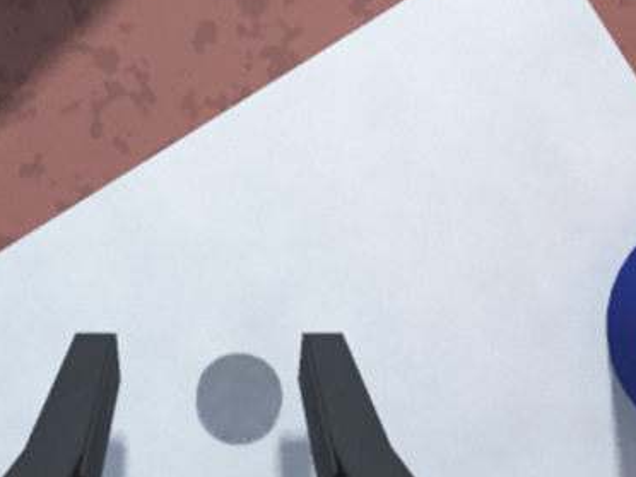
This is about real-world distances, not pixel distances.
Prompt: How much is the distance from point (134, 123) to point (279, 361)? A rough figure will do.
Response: Between point (134, 123) and point (279, 361), the distance is 7 cm.

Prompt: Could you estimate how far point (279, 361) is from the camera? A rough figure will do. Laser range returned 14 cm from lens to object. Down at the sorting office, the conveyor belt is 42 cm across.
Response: The depth of point (279, 361) is 14 cm.

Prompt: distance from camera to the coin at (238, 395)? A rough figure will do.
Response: The distance between the lens and the coin at (238, 395) is 14 cm.

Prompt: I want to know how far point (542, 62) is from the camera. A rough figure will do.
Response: The scene depth at point (542, 62) is 15 cm.

